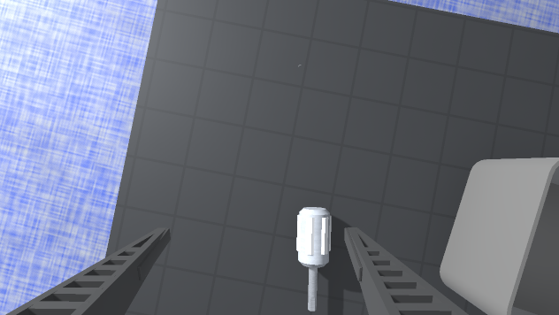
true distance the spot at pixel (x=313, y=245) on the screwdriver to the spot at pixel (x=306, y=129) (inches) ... 3.4
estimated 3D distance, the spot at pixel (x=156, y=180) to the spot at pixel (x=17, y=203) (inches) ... 4.2
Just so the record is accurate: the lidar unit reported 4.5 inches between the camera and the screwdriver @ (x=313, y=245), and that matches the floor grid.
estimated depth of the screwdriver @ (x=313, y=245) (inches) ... 4.5
